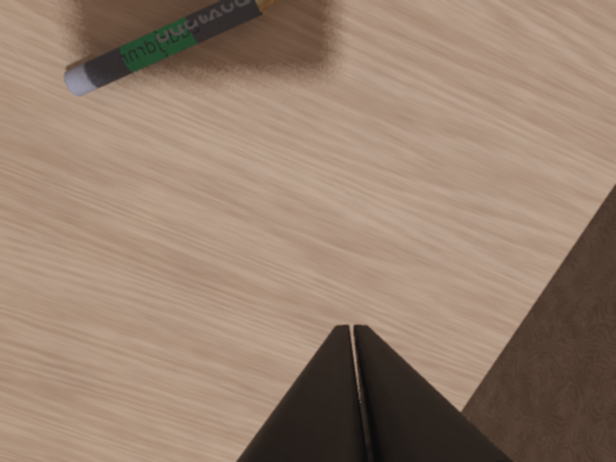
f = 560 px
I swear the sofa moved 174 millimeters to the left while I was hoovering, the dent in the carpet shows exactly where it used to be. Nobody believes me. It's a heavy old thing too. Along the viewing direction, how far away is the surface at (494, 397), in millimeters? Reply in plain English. The range from the camera to the surface at (494, 397) is 801 millimeters.
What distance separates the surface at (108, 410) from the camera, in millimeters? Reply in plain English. The surface at (108, 410) sits 403 millimeters from the camera.
